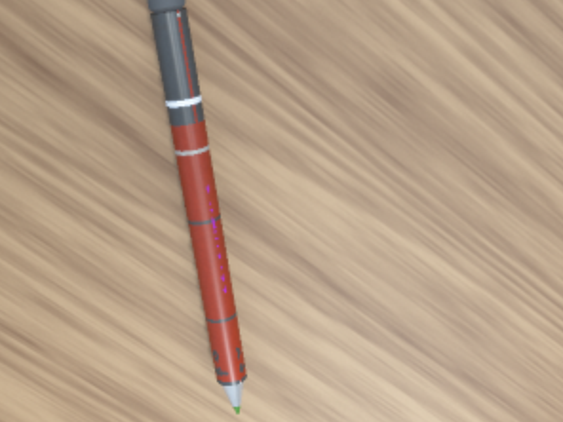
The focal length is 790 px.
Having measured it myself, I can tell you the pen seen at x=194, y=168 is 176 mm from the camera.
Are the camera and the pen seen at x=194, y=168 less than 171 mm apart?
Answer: no
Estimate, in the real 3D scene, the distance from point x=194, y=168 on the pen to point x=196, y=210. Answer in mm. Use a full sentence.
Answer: In the real scene, point x=194, y=168 on the pen and point x=196, y=210 are separated by 10 mm, point to point.
